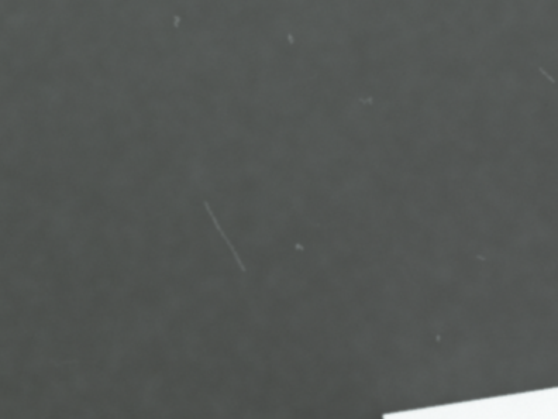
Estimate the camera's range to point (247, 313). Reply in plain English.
The camera is 21.9cm from point (247, 313).

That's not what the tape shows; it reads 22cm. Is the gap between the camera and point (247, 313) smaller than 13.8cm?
No

